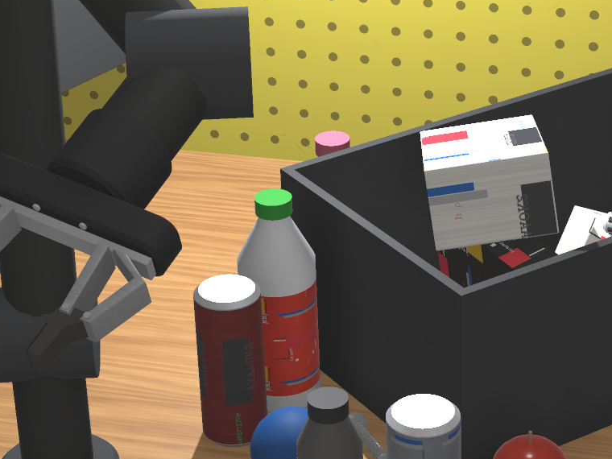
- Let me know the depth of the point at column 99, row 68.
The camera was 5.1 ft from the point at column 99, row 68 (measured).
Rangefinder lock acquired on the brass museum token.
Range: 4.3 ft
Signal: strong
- 5.1 ft
